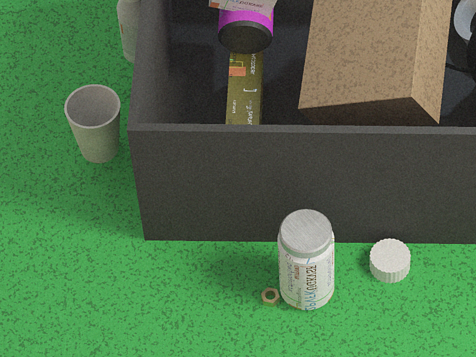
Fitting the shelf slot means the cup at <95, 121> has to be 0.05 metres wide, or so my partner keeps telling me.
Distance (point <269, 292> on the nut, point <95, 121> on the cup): 0.32 metres
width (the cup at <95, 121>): 0.06 metres
